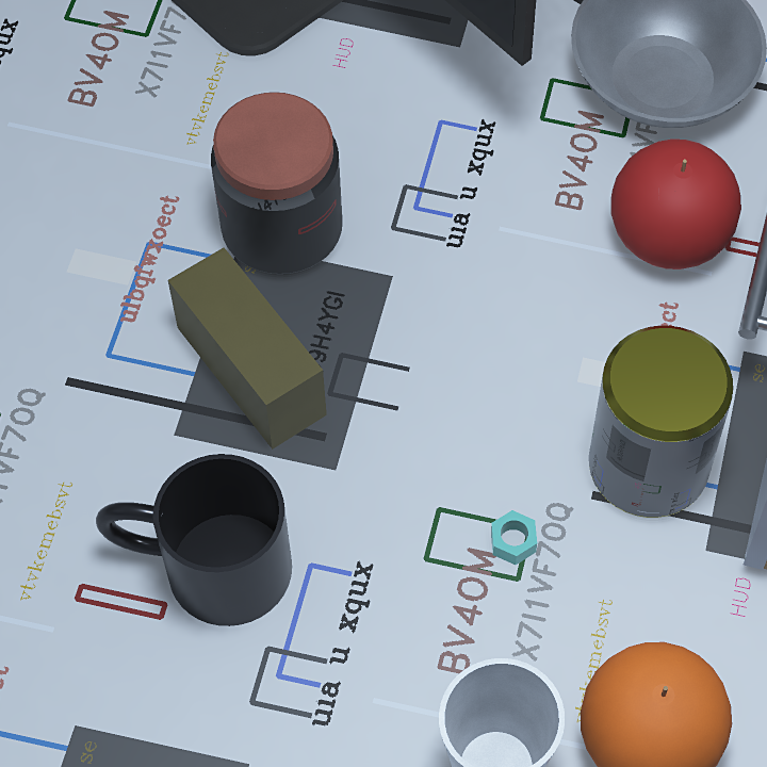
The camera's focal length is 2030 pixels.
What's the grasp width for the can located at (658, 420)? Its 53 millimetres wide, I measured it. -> 53 millimetres
